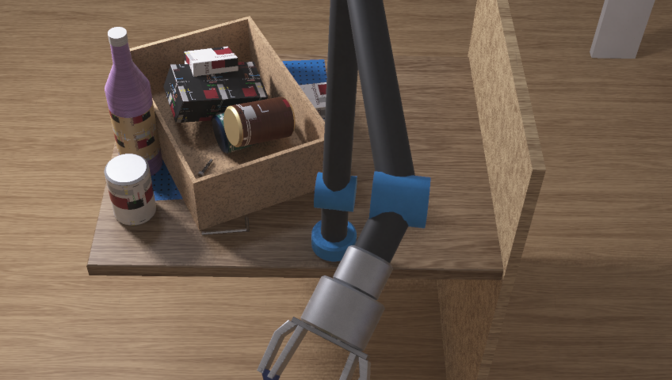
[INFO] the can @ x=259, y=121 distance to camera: 157.9 cm
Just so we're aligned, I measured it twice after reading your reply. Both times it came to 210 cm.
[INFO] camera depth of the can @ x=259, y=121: 210 cm
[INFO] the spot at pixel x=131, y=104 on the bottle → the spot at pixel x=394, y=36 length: 223.7 cm
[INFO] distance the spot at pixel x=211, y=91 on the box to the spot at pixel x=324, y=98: 30.4 cm
